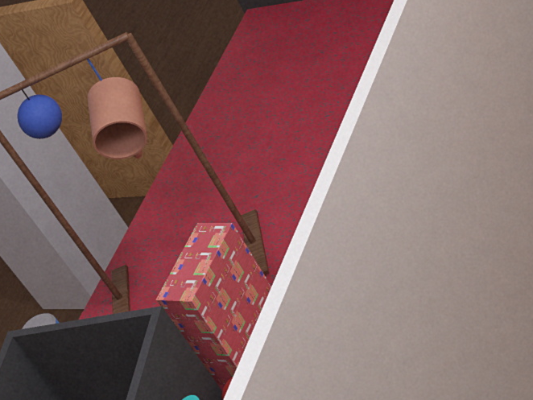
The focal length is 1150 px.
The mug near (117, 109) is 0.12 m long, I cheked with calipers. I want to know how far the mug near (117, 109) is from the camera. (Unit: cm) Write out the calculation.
True size ≈ 12.0 cm (as stated)
Endpoints: (112, 77), (122, 158)
Size in the image = √((122 − 112)² + (158 − 77)²) = 82 px
Distance from the camera = focal length × true size ÷ size in the image = 1150 × 12.0 ÷ 82 = 168.3 cm
